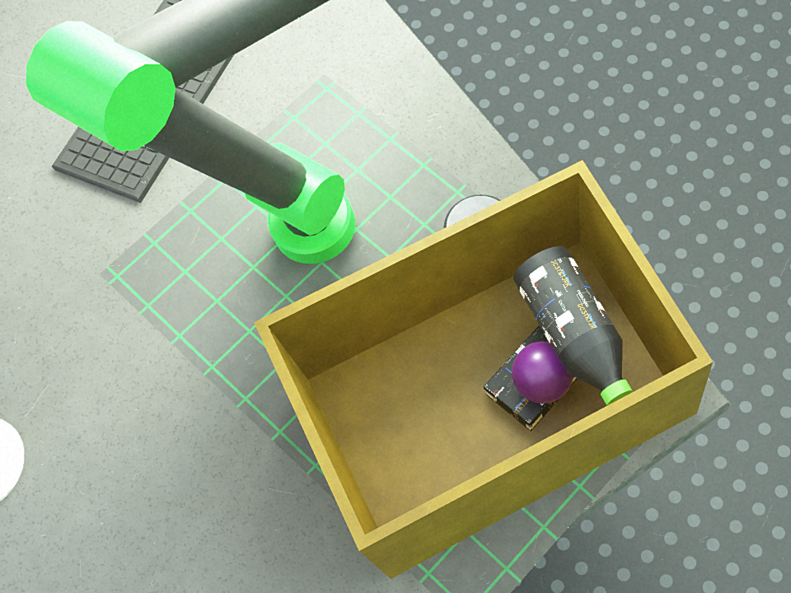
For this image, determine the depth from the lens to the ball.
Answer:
111.9 cm
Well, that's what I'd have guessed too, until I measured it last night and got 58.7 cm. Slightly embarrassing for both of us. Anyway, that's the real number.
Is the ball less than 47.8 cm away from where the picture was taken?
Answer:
No
